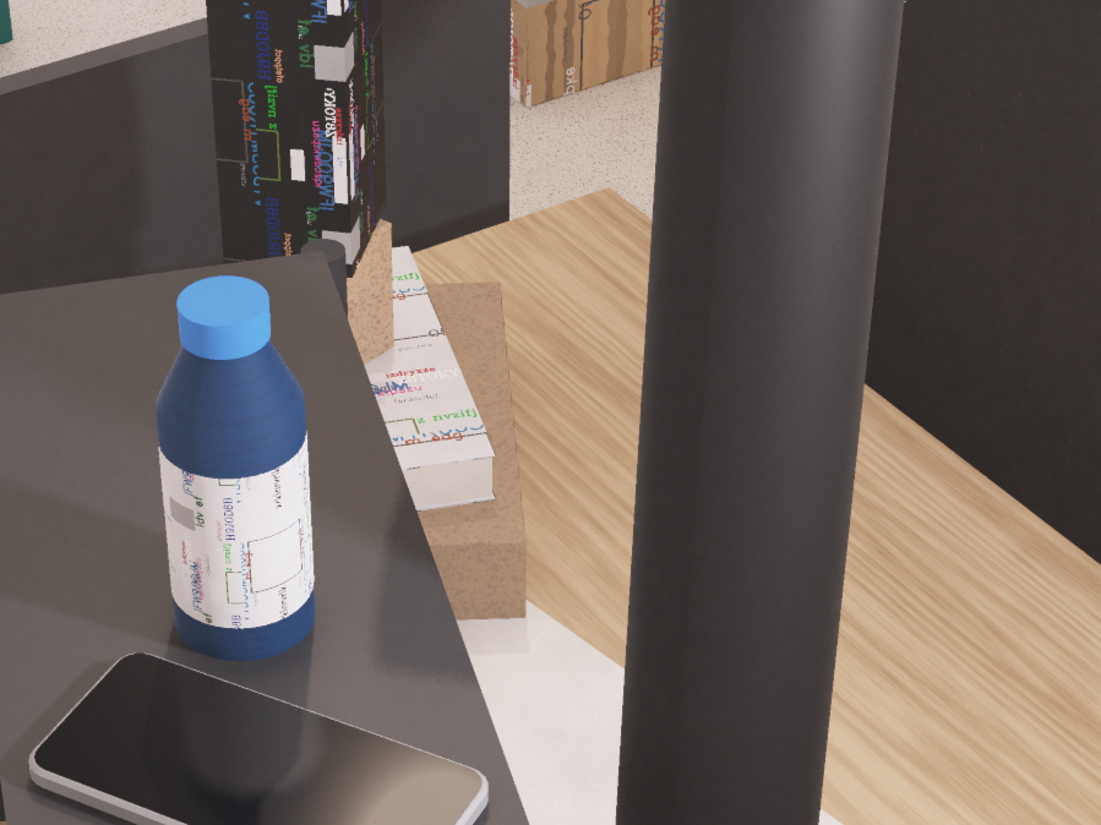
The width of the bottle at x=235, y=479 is 49 mm.
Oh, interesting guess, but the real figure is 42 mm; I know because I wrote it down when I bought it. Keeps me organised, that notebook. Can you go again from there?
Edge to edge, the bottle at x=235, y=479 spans 42 mm.
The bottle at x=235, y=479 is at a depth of 770 mm.
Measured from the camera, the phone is 758 mm away.
